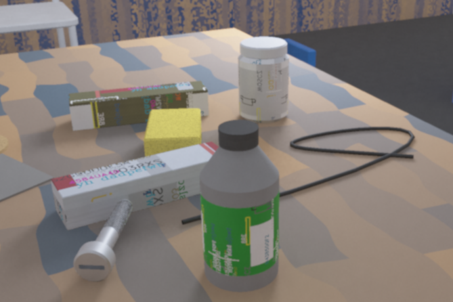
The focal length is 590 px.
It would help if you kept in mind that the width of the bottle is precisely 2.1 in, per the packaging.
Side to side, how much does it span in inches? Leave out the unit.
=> 2.1
